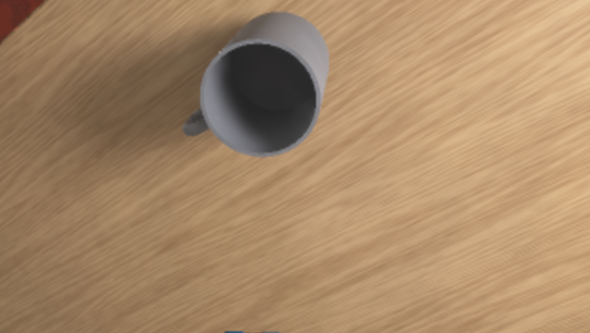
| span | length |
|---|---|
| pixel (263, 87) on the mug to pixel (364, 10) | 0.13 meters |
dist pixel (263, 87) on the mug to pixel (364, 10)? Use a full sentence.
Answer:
Pixel (263, 87) on the mug and pixel (364, 10) are 0.13 meters apart.
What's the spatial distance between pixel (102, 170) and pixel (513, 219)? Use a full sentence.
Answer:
The vector from pixel (102, 170) to pixel (513, 219) has a length of 0.485 meters.
